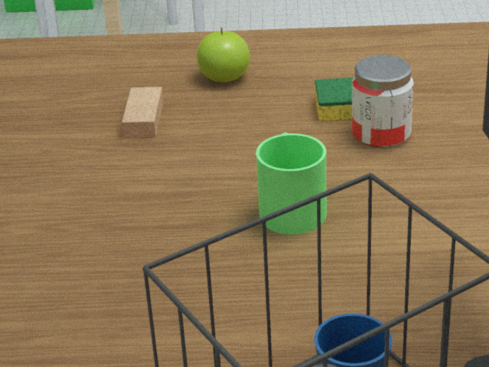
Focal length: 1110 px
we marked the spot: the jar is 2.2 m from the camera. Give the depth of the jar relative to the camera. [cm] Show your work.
Distance from the camera = 220.0 cm (your figure)
Answer: 220.0 cm
